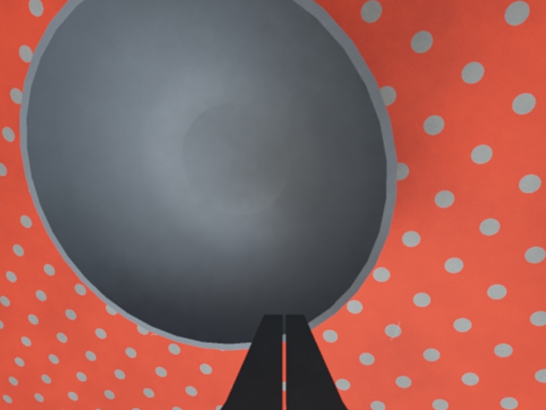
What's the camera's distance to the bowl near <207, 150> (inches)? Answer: 6.4 inches
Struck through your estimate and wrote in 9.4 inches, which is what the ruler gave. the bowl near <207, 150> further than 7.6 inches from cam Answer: yes
